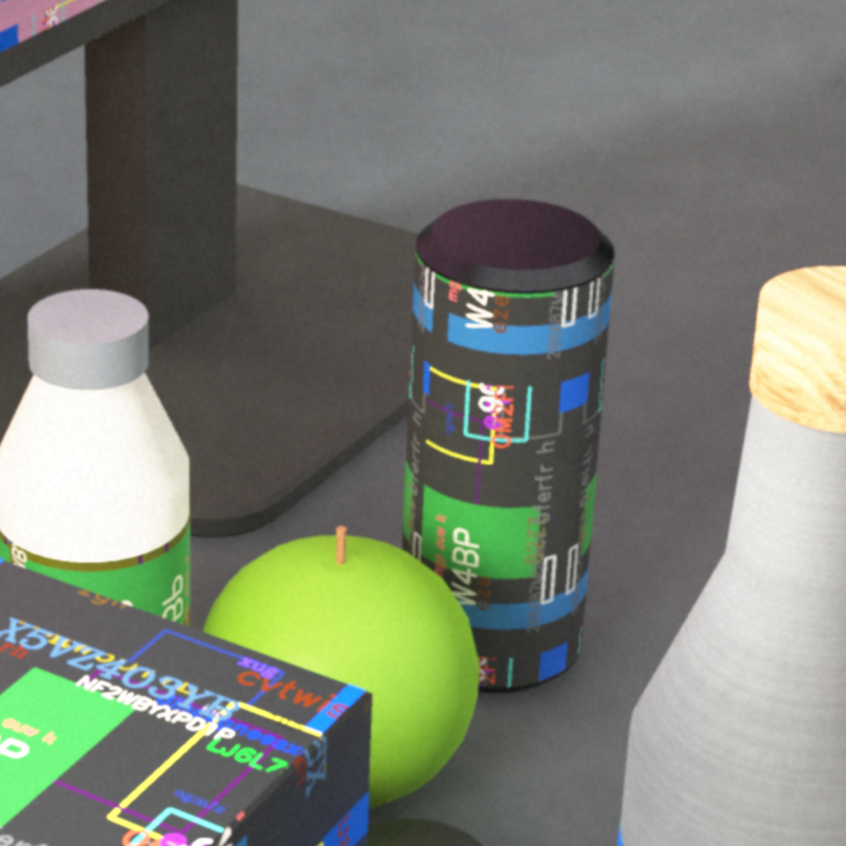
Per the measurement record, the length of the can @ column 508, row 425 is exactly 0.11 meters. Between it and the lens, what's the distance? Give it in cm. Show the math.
Physical size ≈ 11.0 cm (as stated)
Edges: (481, 692), (519, 200)
Apparent size = √((519 - 481)² + (692 - 200)²) = 493 px
Focal length ≈ 2660 px
Distance = focal length × physical size / apparent size = 2660 × 11.0 / 493 = 59.4 cm
